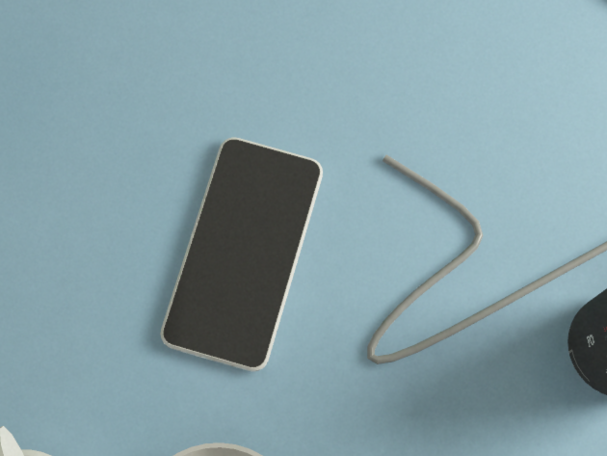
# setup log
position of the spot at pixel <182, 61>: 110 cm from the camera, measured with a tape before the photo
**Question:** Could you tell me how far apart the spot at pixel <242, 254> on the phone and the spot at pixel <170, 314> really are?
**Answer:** 8.6 cm

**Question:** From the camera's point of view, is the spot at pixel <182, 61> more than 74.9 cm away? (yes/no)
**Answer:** Yes

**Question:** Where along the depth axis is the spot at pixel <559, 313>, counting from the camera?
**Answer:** 104.6 cm

